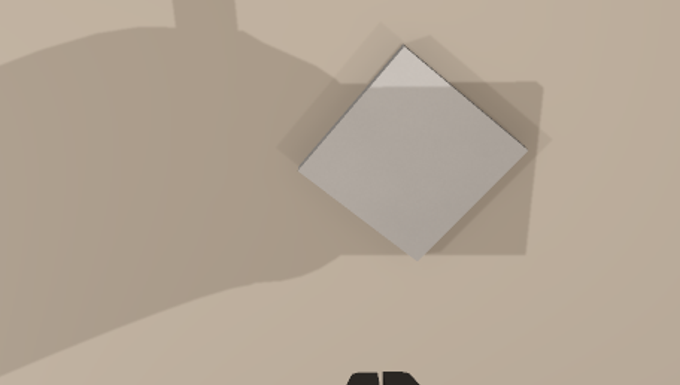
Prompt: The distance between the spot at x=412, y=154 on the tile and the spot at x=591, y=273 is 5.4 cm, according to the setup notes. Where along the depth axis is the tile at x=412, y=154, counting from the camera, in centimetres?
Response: 15.3 cm

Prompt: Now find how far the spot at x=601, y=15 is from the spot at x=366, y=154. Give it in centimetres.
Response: 5.6 cm

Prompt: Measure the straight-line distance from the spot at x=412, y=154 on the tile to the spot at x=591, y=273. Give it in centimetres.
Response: 5.4 cm

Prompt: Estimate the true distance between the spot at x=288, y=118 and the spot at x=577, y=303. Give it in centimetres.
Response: 8.4 cm

